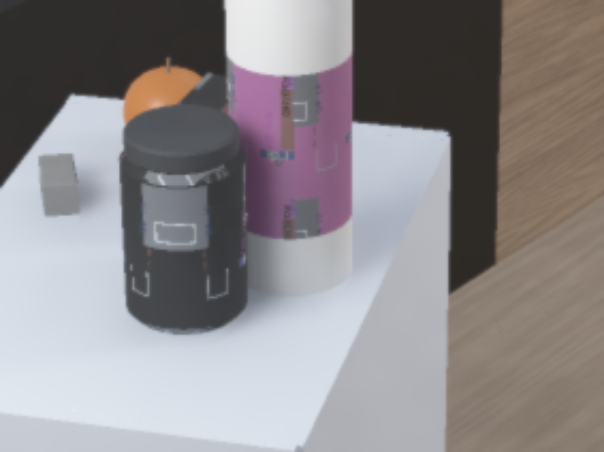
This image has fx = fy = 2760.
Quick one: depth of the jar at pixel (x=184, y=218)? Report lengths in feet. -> 5.3
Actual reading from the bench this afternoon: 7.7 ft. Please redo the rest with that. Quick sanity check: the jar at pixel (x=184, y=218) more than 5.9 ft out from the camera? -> Yes
